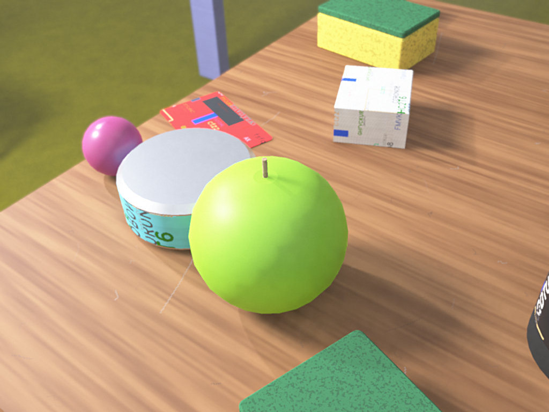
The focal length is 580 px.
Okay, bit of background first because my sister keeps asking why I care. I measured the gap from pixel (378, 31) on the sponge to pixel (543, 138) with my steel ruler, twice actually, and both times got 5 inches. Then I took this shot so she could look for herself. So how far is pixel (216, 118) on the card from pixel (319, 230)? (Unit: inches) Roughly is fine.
7 inches.
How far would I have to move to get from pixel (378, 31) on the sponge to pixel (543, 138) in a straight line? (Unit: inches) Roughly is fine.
5 inches.
